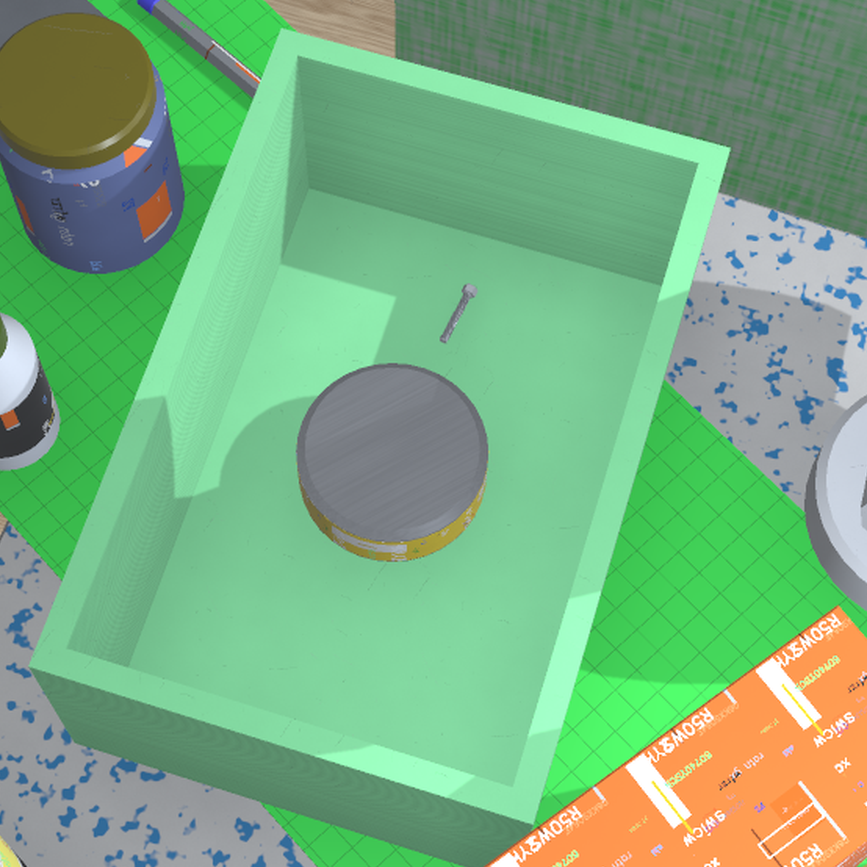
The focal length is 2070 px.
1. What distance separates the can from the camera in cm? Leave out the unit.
90.9
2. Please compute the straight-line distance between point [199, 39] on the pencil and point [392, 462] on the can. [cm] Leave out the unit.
25.6
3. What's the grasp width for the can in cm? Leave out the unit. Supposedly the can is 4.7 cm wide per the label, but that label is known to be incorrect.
8.3
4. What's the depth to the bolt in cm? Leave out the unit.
97.3
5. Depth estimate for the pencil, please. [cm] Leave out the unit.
102.6
